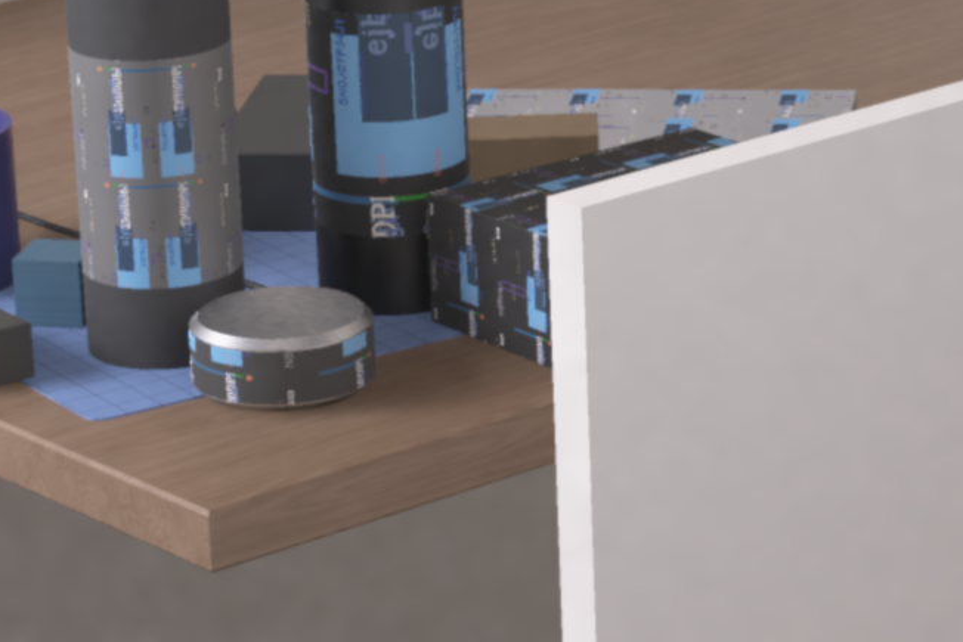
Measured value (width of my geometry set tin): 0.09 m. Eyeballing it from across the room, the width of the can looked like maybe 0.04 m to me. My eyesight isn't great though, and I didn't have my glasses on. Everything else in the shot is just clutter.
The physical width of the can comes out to 0.08 m.
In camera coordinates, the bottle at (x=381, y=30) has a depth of 2.25 m.
